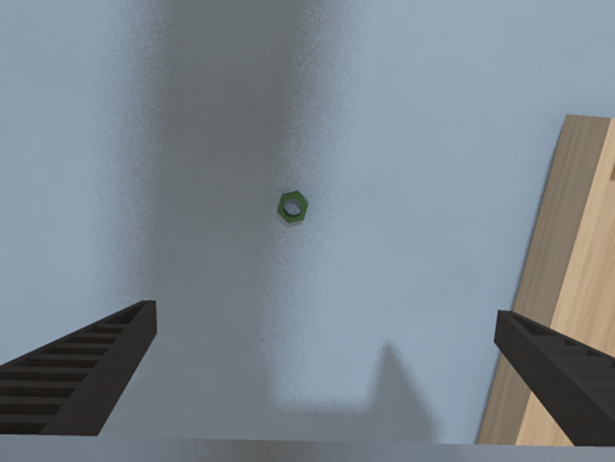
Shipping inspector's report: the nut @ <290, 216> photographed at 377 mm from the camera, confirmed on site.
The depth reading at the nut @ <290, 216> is 377 mm.
